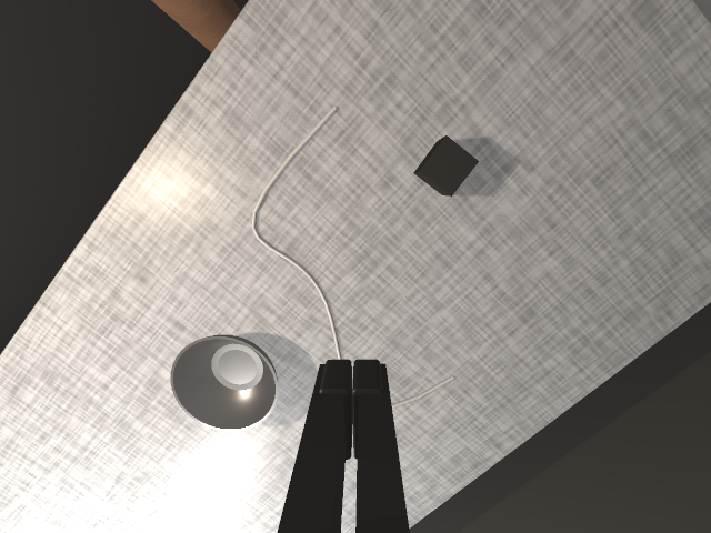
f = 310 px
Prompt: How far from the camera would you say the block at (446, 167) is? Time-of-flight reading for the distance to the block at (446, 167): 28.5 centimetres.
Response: 28.5 centimetres

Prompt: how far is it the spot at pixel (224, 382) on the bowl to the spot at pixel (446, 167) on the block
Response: 35.1 centimetres

